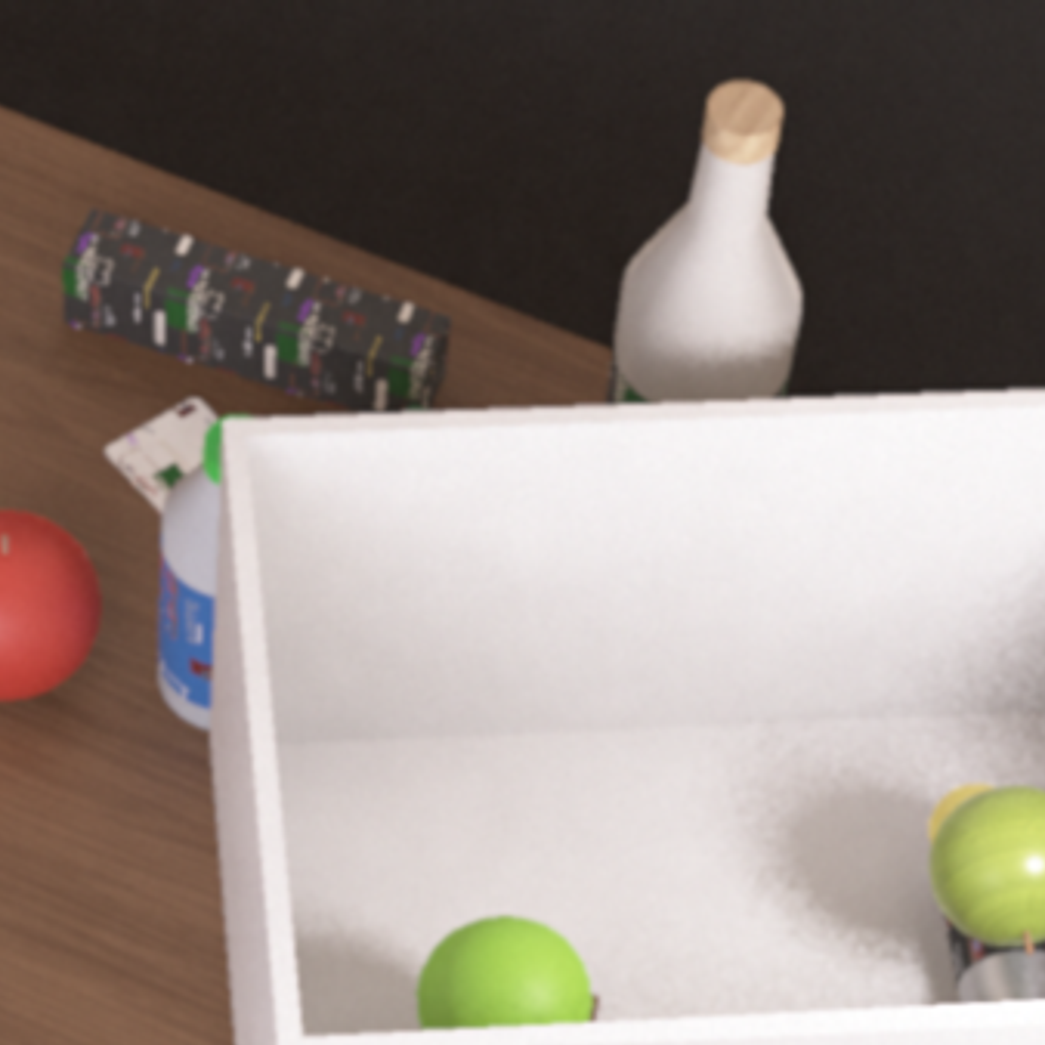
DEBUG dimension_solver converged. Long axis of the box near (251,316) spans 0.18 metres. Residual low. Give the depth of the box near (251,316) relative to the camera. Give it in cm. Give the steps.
Physical size ≈ 18.0 cm (as stated)
Edge pixels: (67, 262), (442, 376)
Apparent size = √((442 - 67)² + (376 - 262)²) = 392 px
Focal length ≈ 4500 px
Distance = focal length · physical size / apparent size = 4500 · 18.0 / 392 = 206.6 cm
